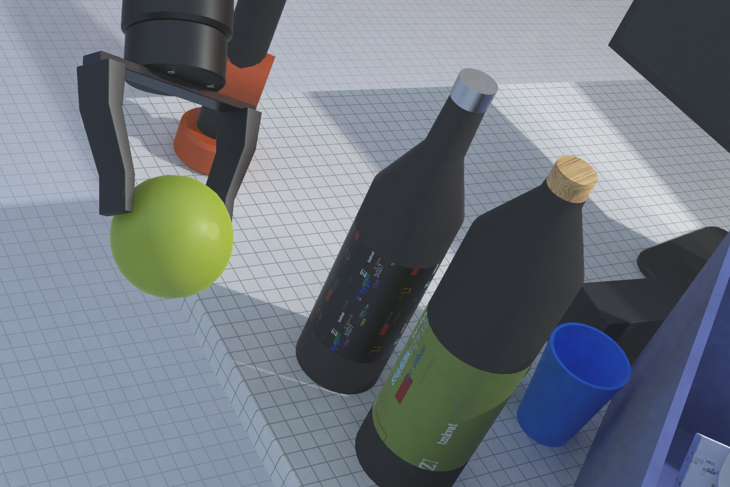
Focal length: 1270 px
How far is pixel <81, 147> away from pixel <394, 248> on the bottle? 1315 millimeters.
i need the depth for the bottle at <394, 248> 952 millimeters.
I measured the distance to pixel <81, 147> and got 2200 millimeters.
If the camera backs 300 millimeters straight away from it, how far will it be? 2500 millimeters.
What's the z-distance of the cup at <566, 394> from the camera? 1068 millimeters.
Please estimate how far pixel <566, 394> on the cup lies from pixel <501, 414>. 80 millimeters.
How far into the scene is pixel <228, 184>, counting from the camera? 830 millimeters.
